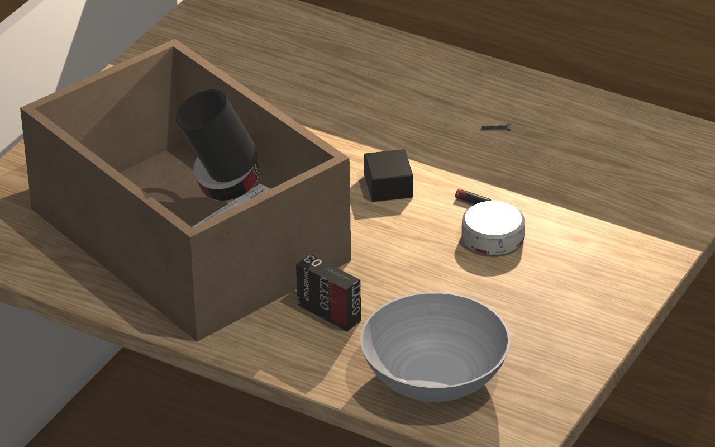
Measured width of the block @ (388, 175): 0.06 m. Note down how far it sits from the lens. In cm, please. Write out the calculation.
True size ≈ 6.0 cm (your figure)
Endpoints: (365, 178), (411, 172)
Size in pixels = sqrt((411 - 365)^2 + (178 - 172)^2) = 46 px
Focal length ≈ 2480 px
Depth = focal length * true size / size in pixels = 2480 * 6.0 / 46 = 323.5 cm
